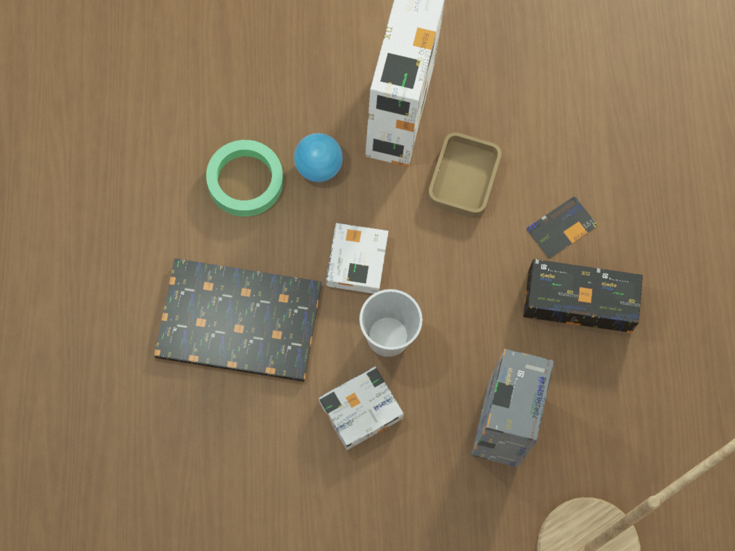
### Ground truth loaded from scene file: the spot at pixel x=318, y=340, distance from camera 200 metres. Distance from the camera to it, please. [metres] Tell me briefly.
That 200 metres doesn't fit this picture. I'd estimate 1.9 metres.

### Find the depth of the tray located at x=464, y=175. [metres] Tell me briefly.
Depth: 1.98 metres.

